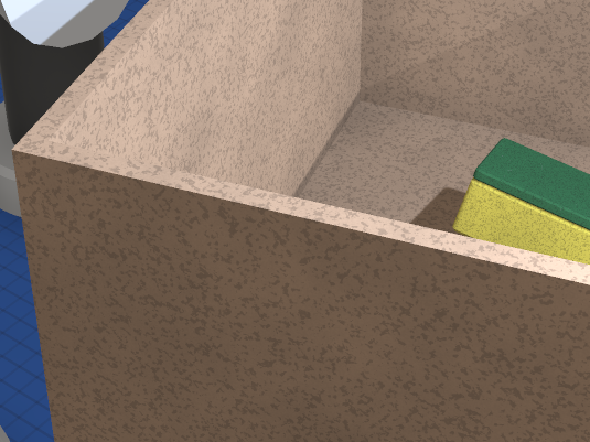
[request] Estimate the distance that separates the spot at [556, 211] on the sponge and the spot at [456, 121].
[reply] Roughly 201 mm.
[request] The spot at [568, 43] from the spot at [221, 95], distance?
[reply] Looks like 264 mm.
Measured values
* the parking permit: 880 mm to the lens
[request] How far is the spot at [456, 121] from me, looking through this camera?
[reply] The spot at [456, 121] sits about 939 mm away.
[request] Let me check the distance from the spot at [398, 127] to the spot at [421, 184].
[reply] approx 62 mm
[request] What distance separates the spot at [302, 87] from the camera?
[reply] The depth is 835 mm.
